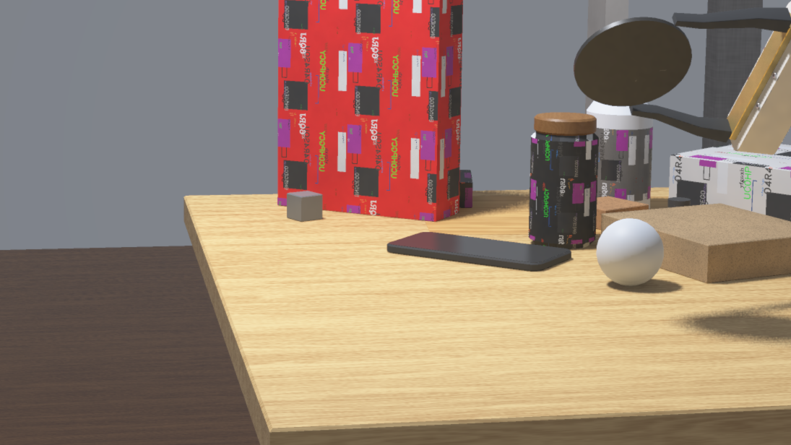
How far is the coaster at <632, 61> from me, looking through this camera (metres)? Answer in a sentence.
The camera is 1.4 m from the coaster at <632, 61>.
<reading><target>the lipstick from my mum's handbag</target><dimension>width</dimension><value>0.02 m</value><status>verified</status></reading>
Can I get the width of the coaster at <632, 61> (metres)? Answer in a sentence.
I'd estimate 0.09 m.
